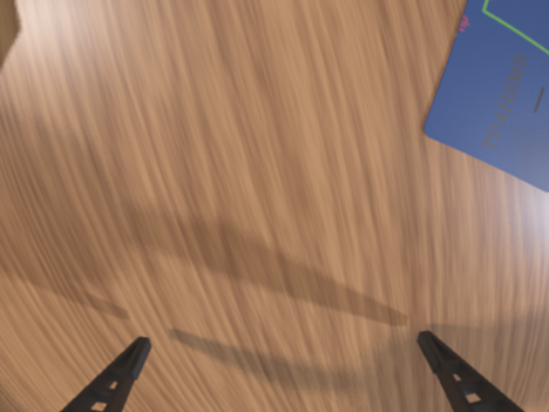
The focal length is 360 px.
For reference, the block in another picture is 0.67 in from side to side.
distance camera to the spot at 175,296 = 4 in
